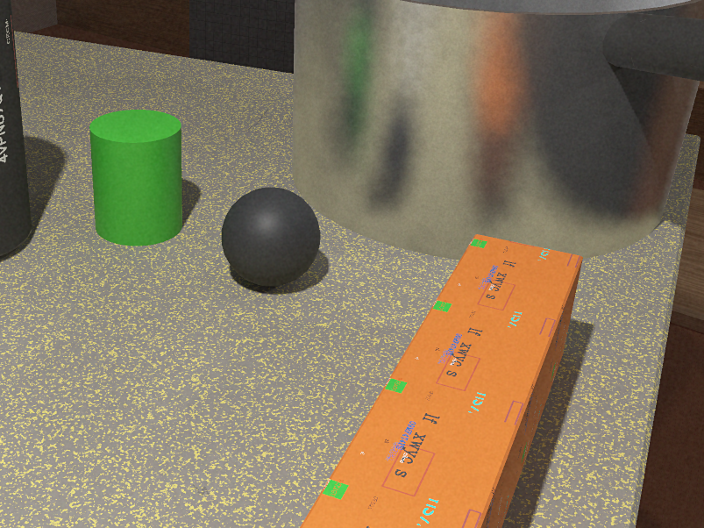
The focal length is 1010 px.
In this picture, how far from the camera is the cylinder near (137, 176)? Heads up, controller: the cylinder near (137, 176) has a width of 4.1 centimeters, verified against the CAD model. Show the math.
True size ≈ 4.1 cm (as stated)
Edge pixels: (93, 178), (180, 177)
Apparent size = √((180 − 93)² + (178 − 177)²) = 87 px
Distance = focal length × true size / apparent size = 1010 × 4.1 / 87 = 47.6 cm
